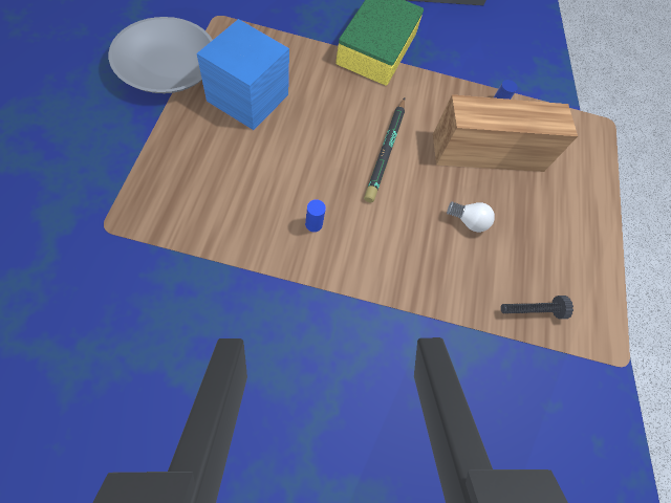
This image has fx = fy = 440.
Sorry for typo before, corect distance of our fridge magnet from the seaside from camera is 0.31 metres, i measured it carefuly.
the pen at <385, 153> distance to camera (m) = 0.398
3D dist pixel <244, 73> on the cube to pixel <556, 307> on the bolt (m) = 0.317
